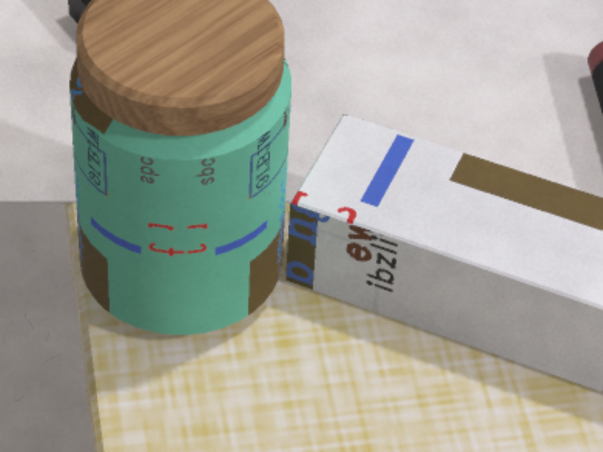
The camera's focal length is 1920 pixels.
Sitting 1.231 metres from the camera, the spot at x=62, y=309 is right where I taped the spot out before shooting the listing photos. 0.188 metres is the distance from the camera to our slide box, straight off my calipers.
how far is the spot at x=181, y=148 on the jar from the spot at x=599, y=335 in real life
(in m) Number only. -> 0.122
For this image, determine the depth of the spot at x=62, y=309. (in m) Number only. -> 1.231
